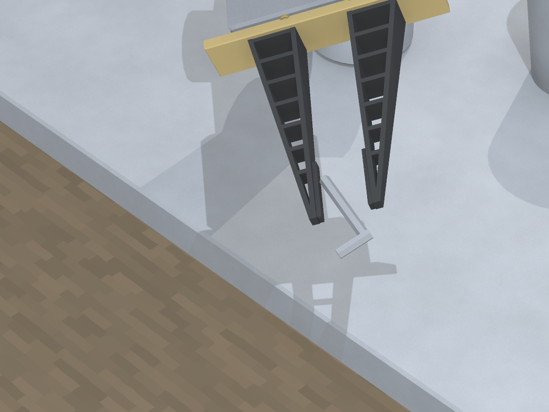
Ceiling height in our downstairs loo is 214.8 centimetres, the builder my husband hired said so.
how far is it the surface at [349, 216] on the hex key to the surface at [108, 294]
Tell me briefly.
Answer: Around 125.8 centimetres.
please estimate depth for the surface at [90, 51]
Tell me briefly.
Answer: Looks like 118.2 centimetres.
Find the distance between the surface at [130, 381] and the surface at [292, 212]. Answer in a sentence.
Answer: I'd say 84.9 centimetres.
